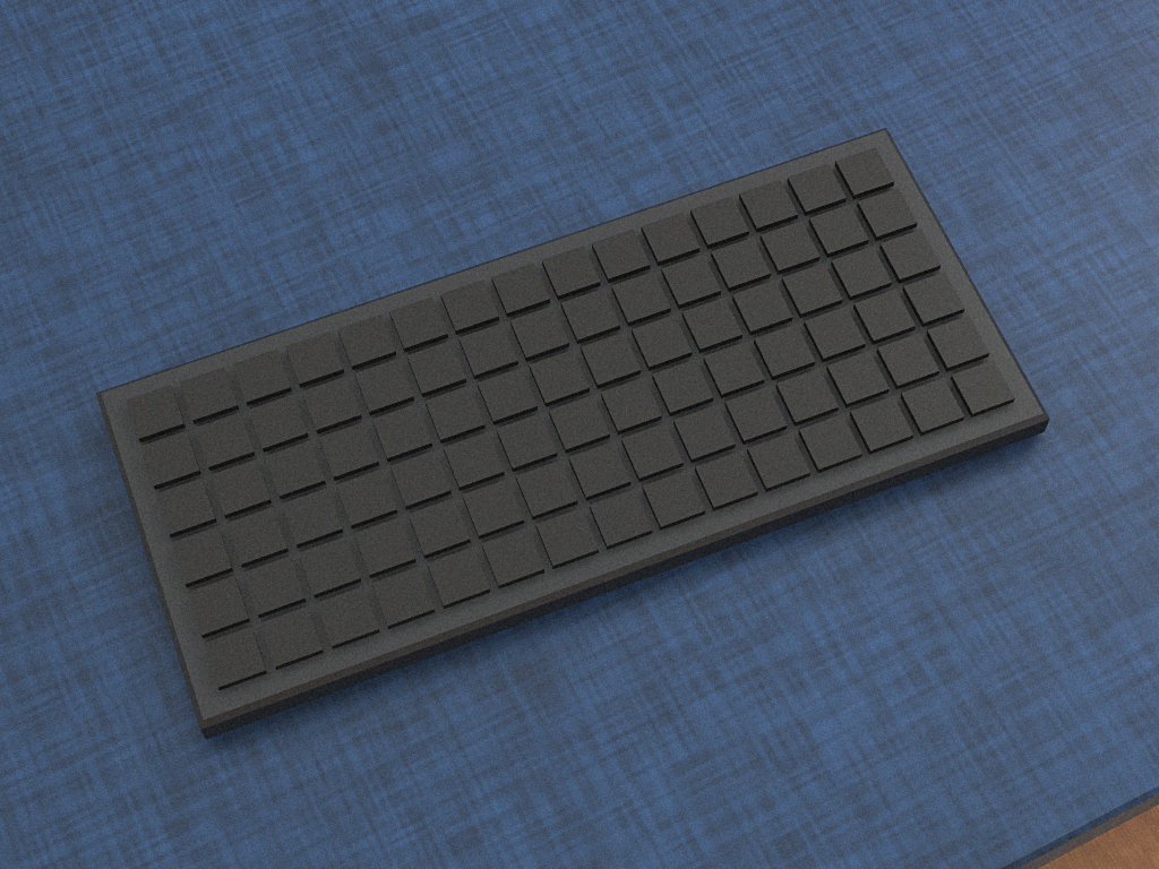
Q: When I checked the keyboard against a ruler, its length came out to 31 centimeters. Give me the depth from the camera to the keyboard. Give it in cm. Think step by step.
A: True size = 31.0 cm (your figure)
Edges: (149, 566), (974, 285)
Size in the image = sqrt((974 - 149)^2 + (566 - 285)^2) = 872 px
Focal length: about 1920 px
Distance = focal length * true size / size in the image = 1920 * 31.0 / 872 = 68.3 cm
